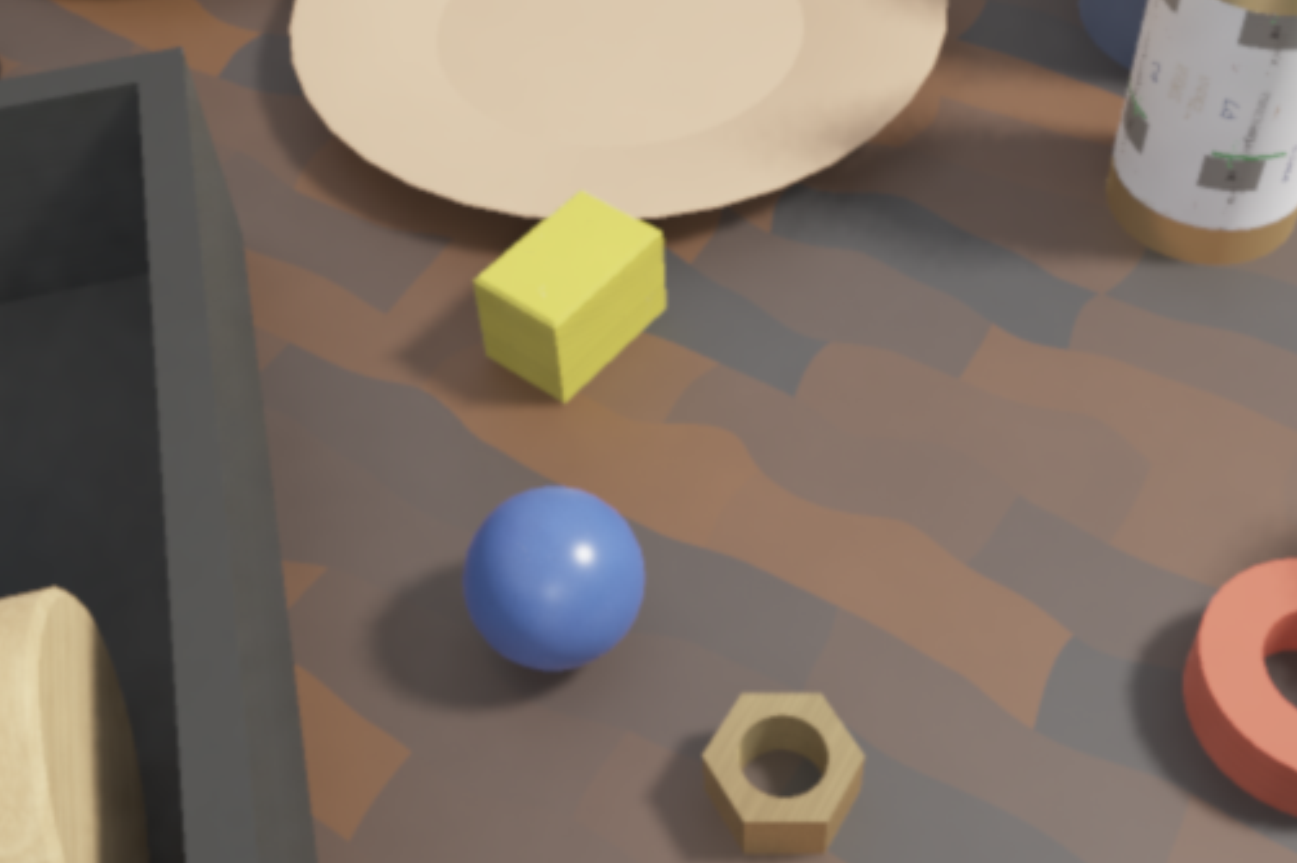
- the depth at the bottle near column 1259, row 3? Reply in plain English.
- The distance between the lens and the bottle near column 1259, row 3 is 41.7 cm.
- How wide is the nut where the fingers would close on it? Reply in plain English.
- Measured across, the nut comes to 3.6 cm.
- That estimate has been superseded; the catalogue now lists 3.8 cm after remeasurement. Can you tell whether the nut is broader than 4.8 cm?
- no
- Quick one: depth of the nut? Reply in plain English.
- The z-distance from the camera to the nut is 40.1 cm.
